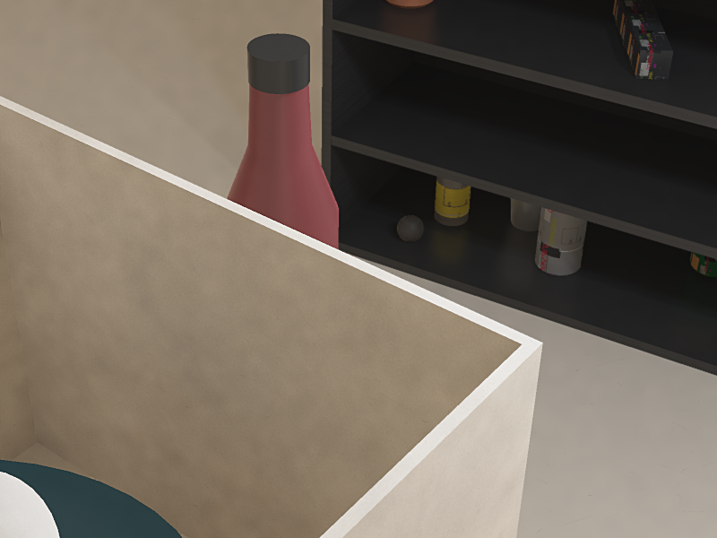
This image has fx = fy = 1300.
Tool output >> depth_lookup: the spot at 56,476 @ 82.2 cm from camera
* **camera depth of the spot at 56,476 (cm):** 82.2
